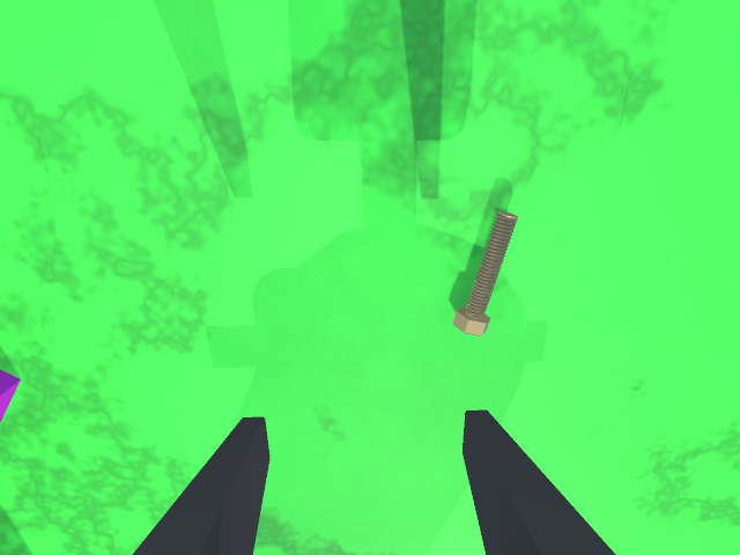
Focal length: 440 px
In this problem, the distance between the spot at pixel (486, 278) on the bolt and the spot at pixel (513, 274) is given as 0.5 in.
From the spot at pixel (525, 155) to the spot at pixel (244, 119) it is 3.1 in.
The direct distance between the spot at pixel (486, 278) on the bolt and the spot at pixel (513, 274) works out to 0.5 in.
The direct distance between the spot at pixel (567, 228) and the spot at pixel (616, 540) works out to 5.5 in.
